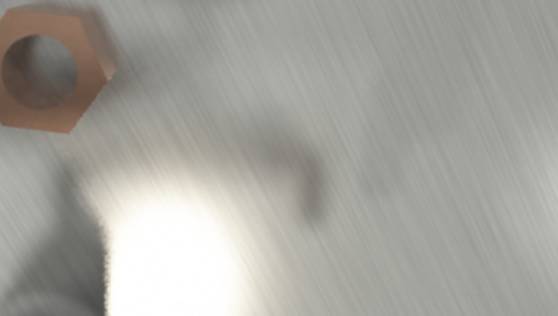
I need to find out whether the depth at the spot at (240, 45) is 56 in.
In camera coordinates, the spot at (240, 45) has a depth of 7 in.
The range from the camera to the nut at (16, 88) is 6.4 in.
